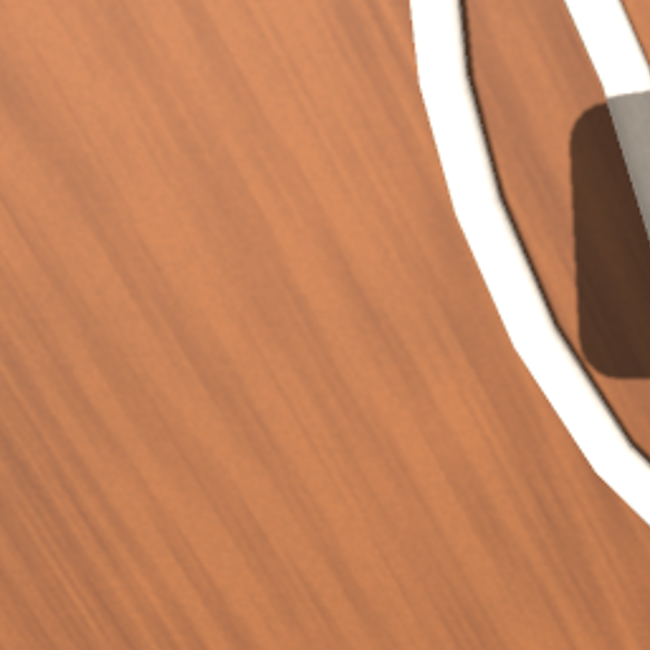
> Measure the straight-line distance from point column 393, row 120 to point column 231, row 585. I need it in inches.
2.2 inches
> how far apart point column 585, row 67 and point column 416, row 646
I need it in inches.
2.6 inches
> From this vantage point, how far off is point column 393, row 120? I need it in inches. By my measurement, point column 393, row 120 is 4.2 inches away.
4.2 inches
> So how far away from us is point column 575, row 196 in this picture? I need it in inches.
4.2 inches
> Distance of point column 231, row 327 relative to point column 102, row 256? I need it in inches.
0.6 inches
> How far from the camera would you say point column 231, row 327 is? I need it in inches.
4.6 inches
